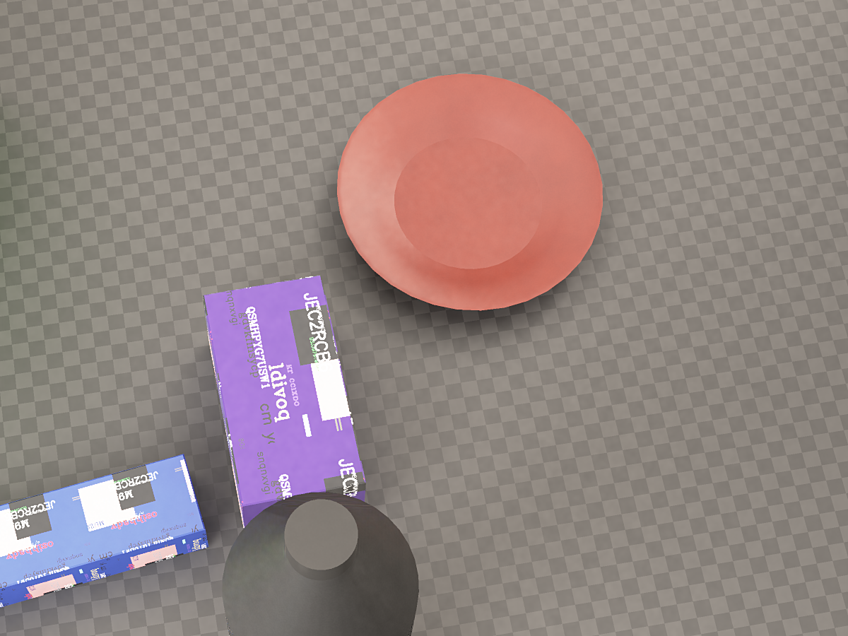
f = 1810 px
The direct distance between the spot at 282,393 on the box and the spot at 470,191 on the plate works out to 212 mm.
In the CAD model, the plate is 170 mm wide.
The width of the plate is 170 mm.
